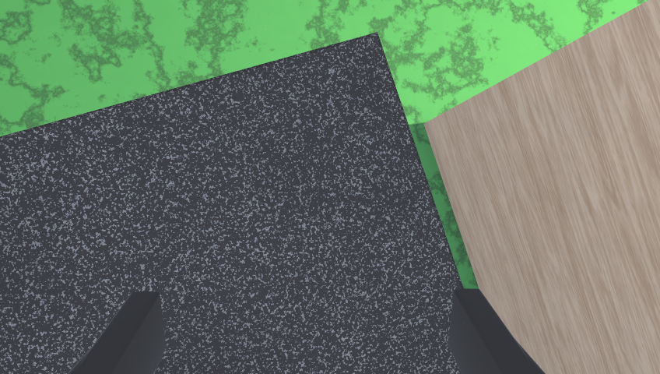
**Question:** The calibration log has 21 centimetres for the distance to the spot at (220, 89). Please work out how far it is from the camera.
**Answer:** 21 centimetres

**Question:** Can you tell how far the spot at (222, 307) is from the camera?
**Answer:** 20.4 centimetres

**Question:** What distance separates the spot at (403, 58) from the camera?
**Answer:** 105.7 centimetres

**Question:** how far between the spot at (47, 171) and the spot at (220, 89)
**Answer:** 8.6 centimetres

